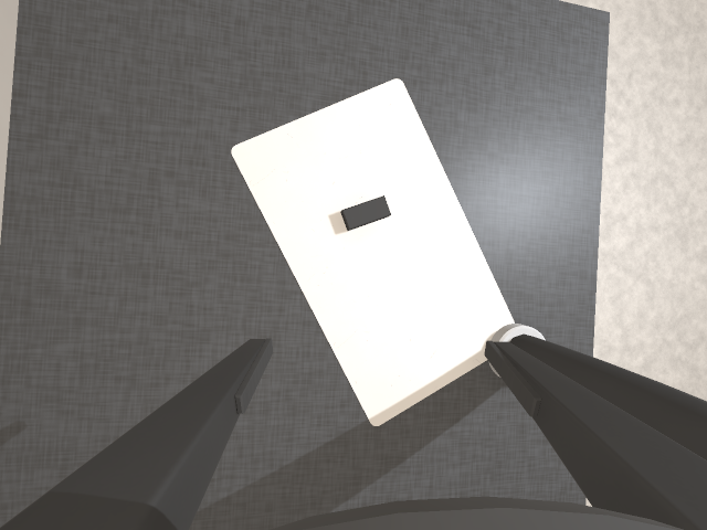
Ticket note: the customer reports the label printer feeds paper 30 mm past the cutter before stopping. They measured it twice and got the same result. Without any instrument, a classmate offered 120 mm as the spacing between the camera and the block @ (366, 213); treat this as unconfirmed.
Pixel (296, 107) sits 385 mm from the camera.
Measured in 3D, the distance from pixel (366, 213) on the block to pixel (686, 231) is 2121 mm.
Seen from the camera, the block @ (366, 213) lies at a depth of 380 mm.
